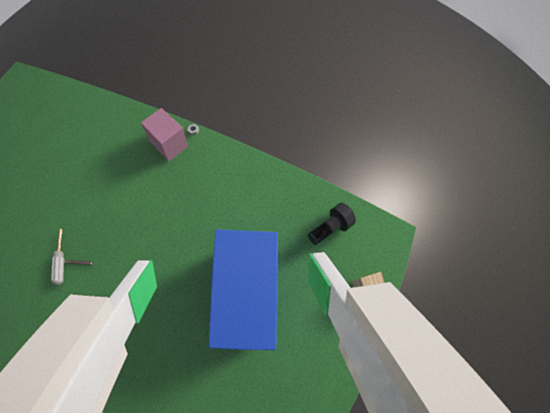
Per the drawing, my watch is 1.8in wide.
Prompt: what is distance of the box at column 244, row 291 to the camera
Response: 10.1in

